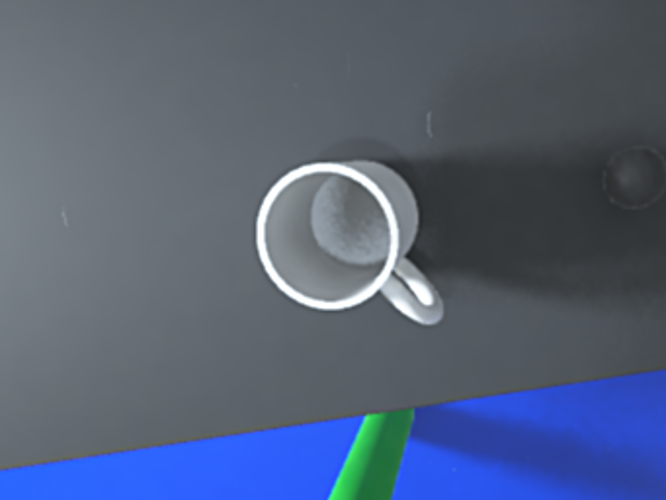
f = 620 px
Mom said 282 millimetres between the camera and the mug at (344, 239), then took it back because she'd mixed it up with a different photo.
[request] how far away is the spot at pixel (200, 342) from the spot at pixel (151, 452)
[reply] 1062 millimetres
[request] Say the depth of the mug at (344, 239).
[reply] 384 millimetres
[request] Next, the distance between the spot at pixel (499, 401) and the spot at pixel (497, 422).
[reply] 46 millimetres
